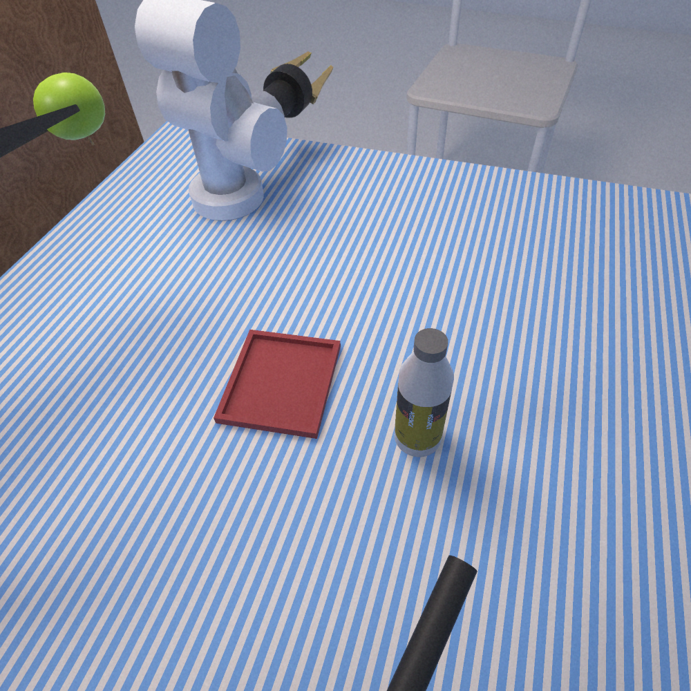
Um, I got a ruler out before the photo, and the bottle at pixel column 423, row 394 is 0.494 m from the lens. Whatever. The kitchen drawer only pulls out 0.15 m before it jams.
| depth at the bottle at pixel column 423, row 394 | 0.494 m |
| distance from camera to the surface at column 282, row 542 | 0.527 m |
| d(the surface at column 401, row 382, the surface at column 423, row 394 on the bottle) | 0.025 m |
